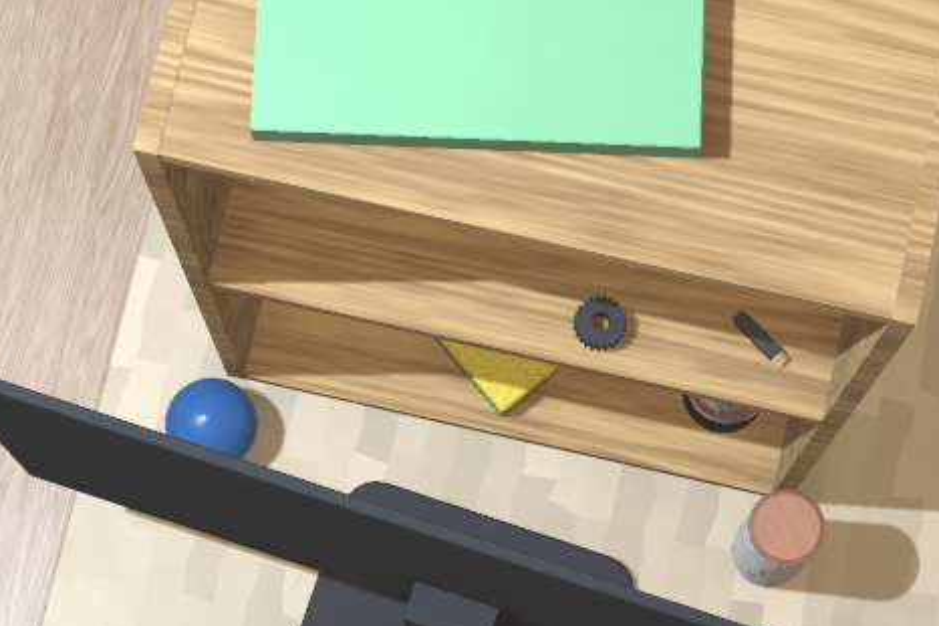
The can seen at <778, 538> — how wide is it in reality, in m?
0.05 metres
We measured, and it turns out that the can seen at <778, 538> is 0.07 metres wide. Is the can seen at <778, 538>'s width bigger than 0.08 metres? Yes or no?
no
